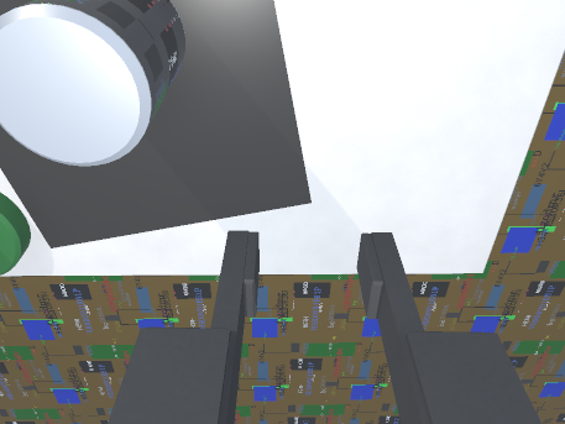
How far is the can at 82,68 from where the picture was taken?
It's roughly 18 cm from the lens.
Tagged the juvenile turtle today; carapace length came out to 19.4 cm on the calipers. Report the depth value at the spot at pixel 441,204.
That's 36.3 cm.
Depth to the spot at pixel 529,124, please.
It's 32.3 cm away.
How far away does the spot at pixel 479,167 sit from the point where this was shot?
Somewhere near 34.4 cm.
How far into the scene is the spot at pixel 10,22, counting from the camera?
I'd estimate 16.9 cm.
